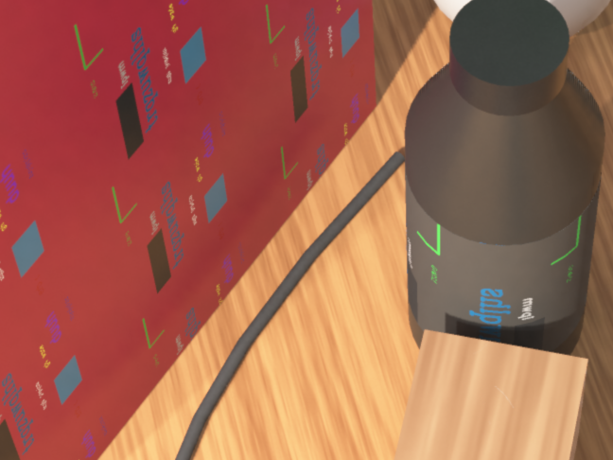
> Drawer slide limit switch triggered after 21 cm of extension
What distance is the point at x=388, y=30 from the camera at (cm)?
around 72.2 cm
